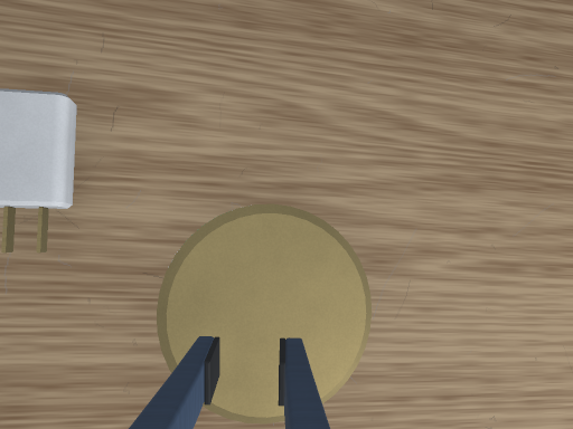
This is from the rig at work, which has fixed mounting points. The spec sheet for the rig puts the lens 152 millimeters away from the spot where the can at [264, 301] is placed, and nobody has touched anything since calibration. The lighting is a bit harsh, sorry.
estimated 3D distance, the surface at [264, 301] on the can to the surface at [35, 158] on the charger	108 millimeters.
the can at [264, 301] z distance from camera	152 millimeters.
